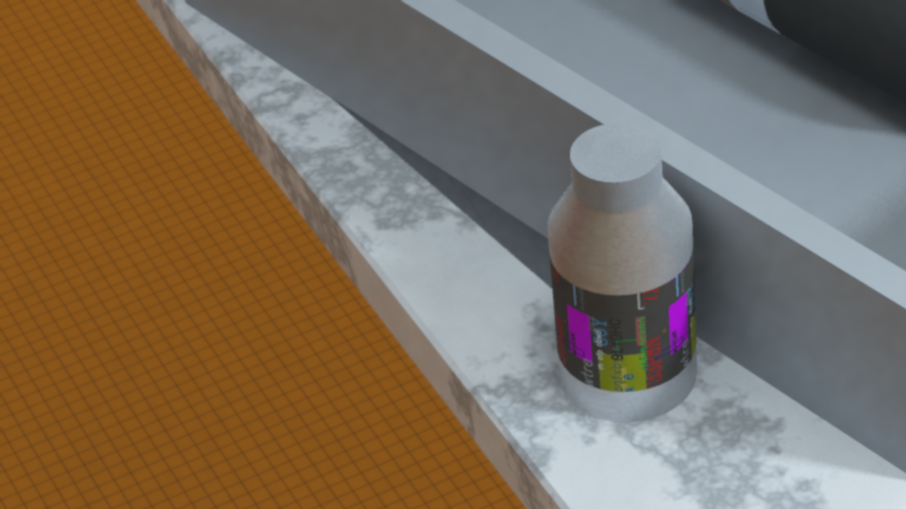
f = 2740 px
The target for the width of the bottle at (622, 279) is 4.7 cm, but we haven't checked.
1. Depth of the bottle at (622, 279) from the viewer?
Along the camera's viewing axis, the bottle at (622, 279) is 90.6 cm out.
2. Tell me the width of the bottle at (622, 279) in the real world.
The width of the bottle at (622, 279) is 4.8 cm.
